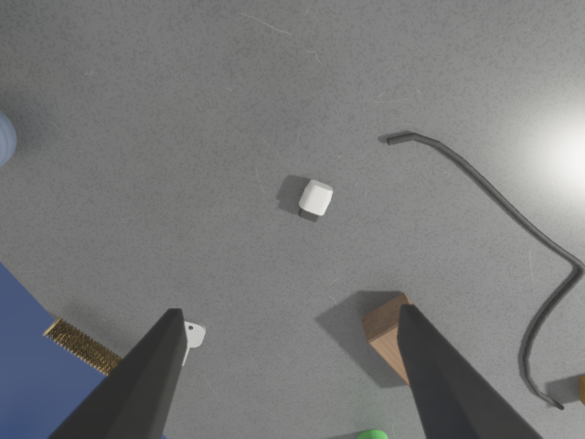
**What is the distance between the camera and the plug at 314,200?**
0.219 m

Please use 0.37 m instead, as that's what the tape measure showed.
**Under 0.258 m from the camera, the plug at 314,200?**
nope

